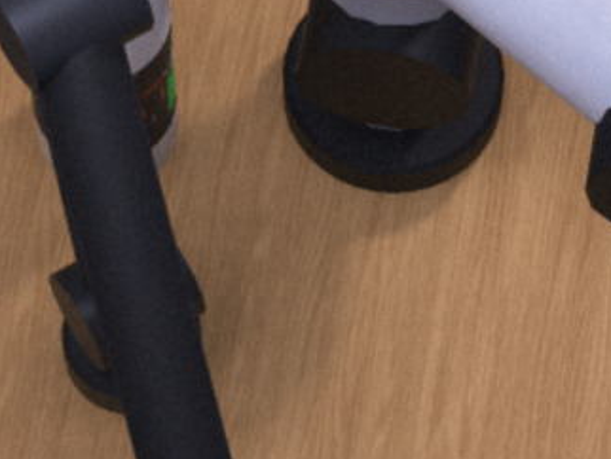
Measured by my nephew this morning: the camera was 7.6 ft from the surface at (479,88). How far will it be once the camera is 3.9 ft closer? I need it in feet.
3.7 ft
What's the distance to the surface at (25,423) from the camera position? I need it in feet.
7.4 ft
